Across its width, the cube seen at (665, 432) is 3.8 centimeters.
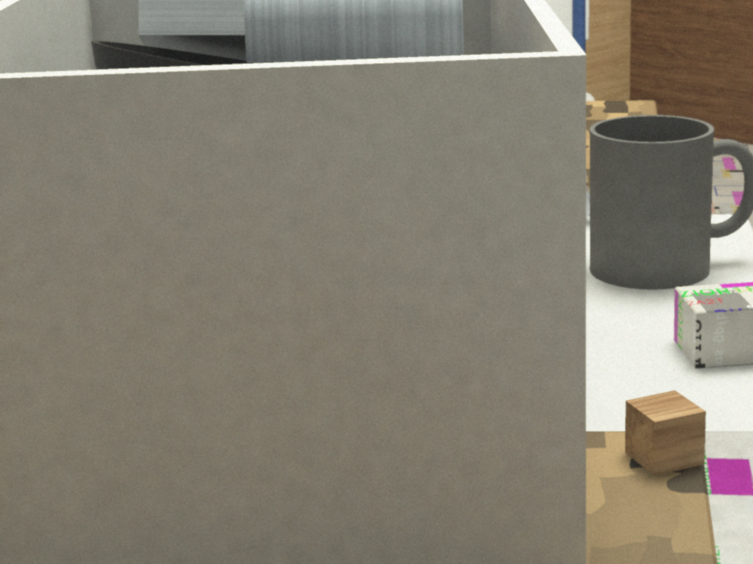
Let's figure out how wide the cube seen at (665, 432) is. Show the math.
Actual span = 3.8 cm (your figure)
No estimate is needed, so the answer is 3.8 cm.
